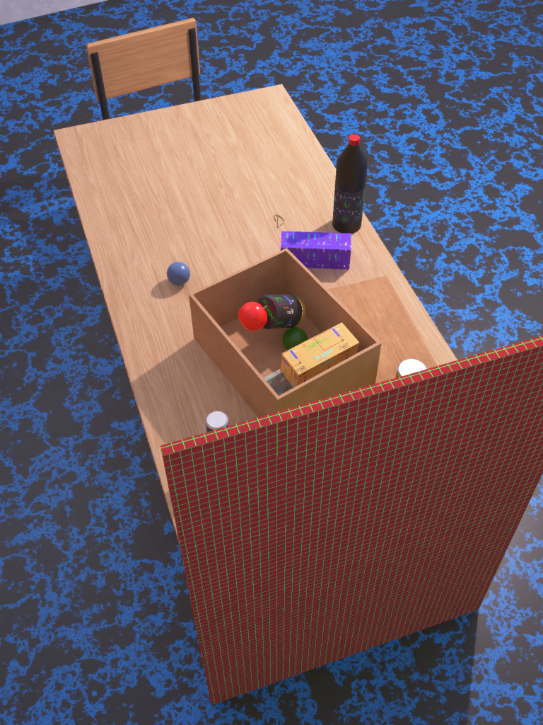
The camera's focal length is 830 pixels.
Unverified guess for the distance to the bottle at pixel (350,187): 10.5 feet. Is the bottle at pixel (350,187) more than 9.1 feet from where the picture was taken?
no

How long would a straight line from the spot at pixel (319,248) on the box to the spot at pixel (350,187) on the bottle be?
0.6 feet

